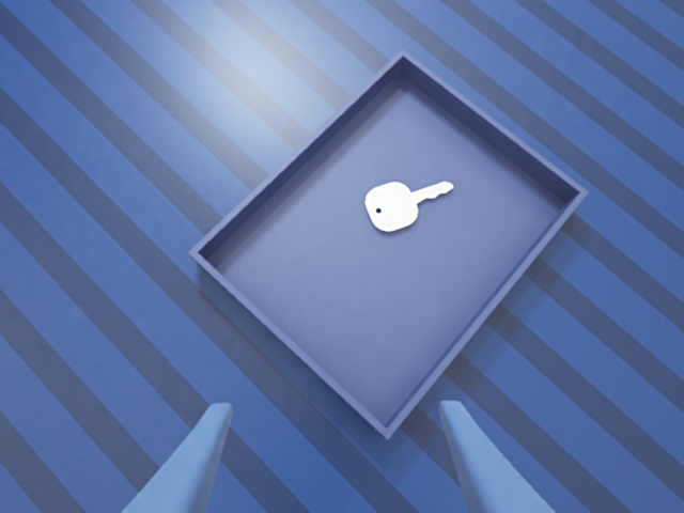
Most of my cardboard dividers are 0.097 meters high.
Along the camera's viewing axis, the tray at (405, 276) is 0.253 meters out.
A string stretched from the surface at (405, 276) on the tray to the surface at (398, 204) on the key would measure 0.039 meters.
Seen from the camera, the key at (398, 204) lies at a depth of 0.26 meters.
